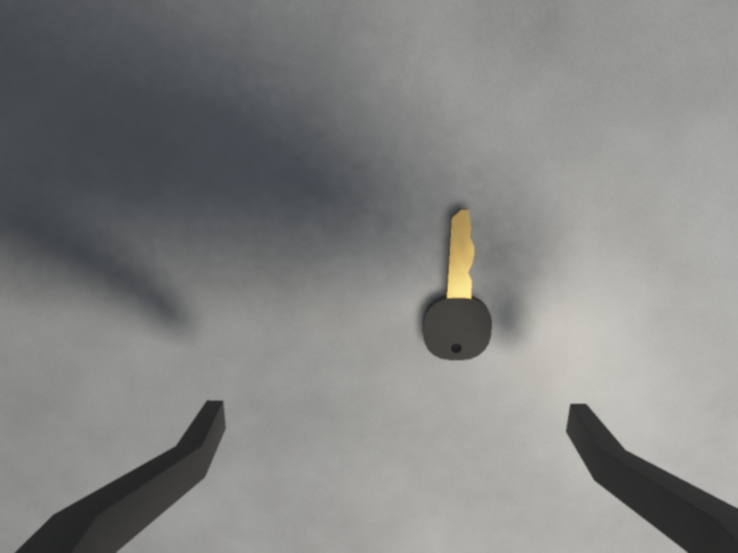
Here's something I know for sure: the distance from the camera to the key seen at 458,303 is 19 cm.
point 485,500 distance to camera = 22.2 cm
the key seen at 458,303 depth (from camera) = 19 cm
